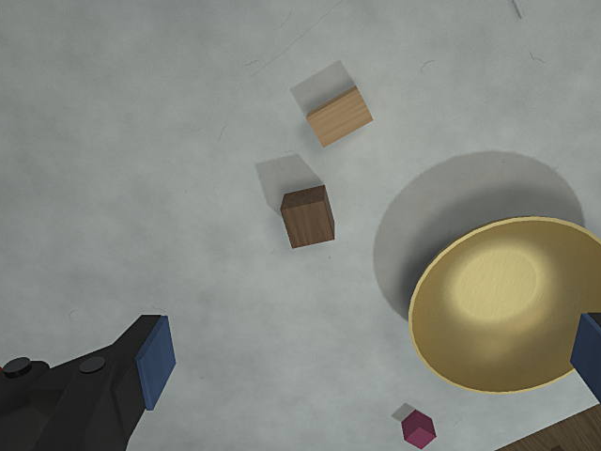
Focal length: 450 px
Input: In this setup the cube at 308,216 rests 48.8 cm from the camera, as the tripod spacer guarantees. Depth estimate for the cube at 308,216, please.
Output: 48.8 cm.
